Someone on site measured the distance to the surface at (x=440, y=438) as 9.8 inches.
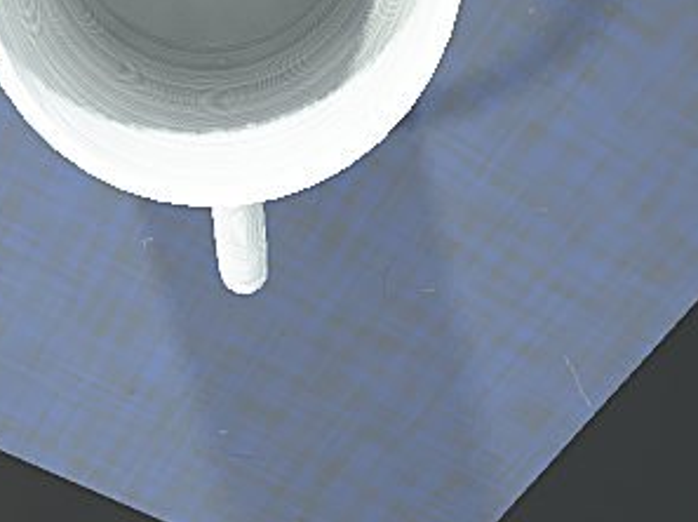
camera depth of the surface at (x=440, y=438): 9.8 inches
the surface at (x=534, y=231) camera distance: 8.9 inches
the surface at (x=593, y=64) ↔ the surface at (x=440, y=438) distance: 3.7 inches
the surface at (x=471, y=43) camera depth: 8.1 inches
